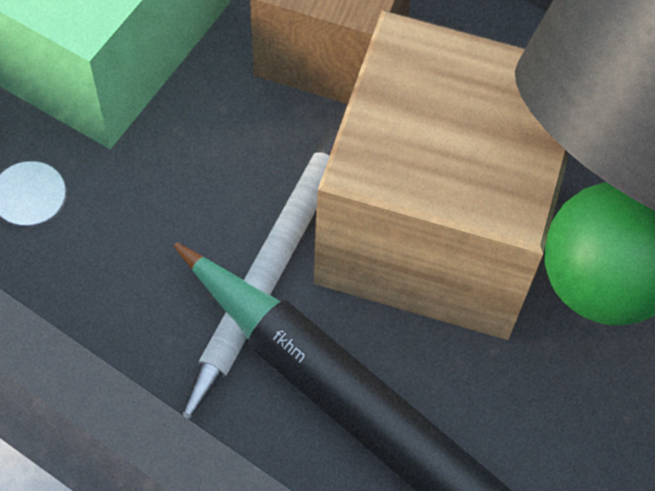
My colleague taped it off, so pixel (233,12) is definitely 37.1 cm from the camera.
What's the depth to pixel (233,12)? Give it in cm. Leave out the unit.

37.1

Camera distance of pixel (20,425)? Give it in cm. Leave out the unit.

28.1

